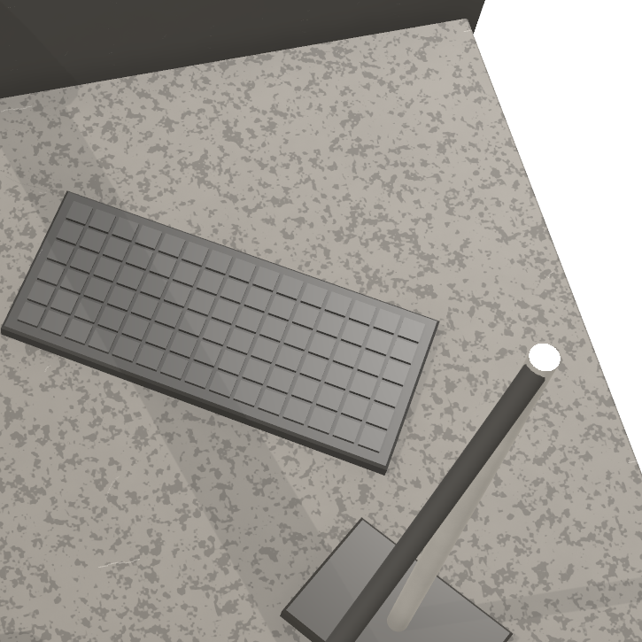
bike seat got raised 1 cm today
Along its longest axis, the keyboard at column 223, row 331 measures 30 cm.
